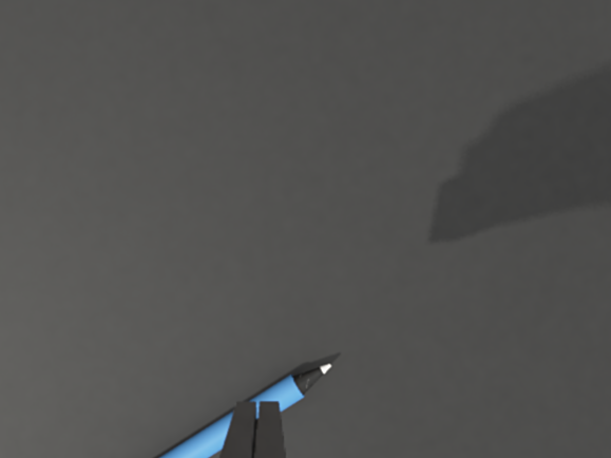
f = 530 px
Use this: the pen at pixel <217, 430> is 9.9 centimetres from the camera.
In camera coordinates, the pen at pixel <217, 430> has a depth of 9.9 centimetres.
